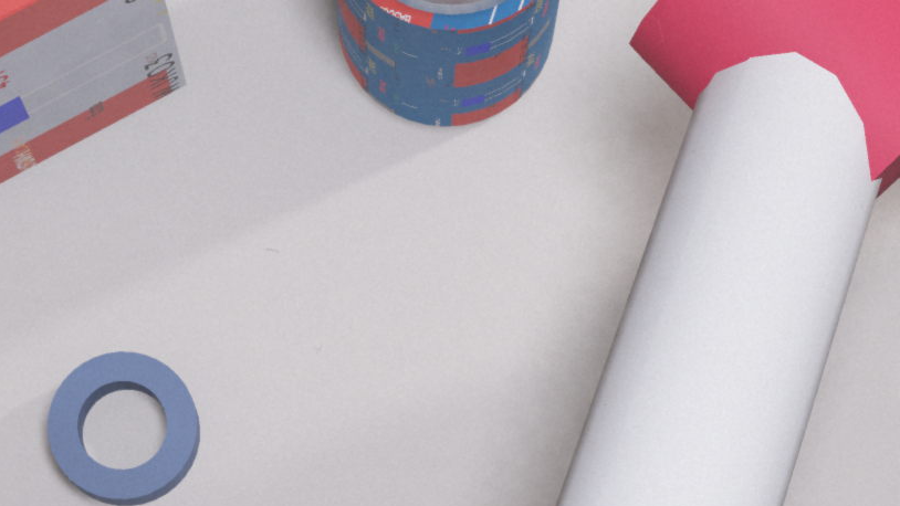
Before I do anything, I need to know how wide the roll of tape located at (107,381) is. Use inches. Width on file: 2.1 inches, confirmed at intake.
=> 2.1 inches wide.
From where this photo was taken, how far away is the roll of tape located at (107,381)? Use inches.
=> 43.6 inches from the camera.
